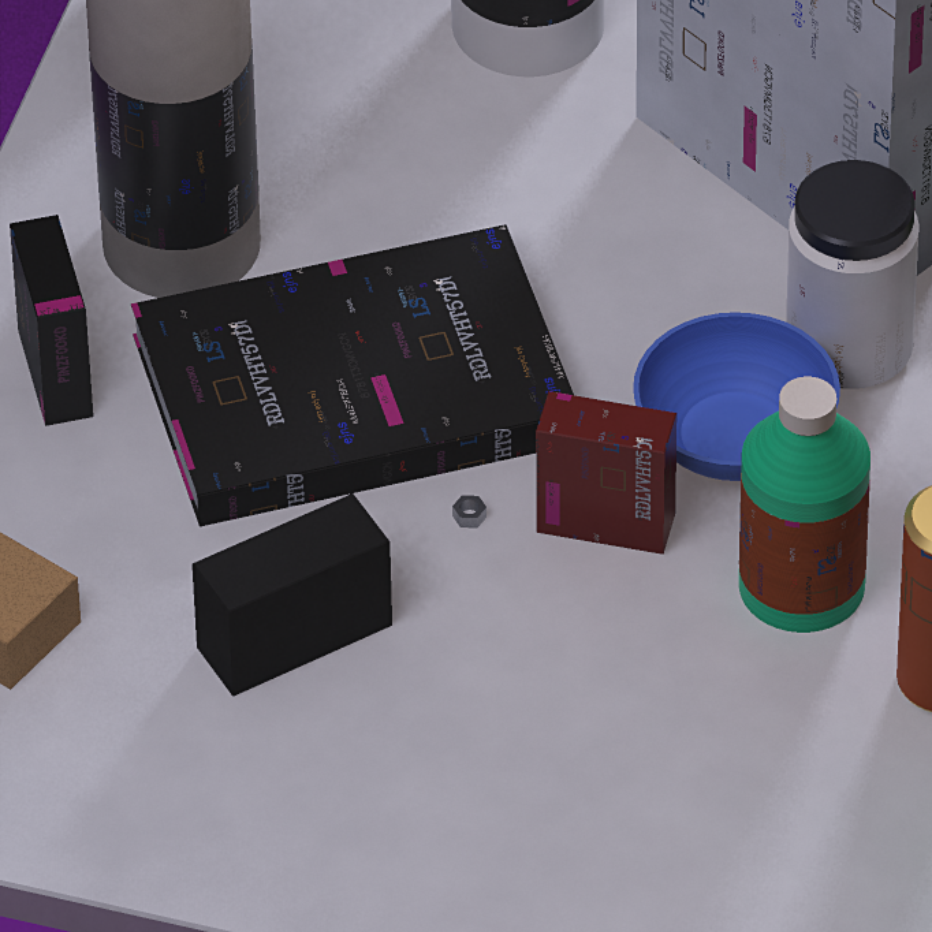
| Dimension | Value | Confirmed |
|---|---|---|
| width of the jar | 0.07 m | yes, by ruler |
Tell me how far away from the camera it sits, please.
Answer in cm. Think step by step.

Actual size = 7.0 cm (as stated)
Edge pixels: (787, 272), (915, 276)
Apparent size = √((915 − 787)² + (276 − 272)²) = 128 px
Focal length ≈ 7650 px
Distance from the camera = focal length × actual size / apparent size = 7650 × 7.0 / 128 = 418.4 cm
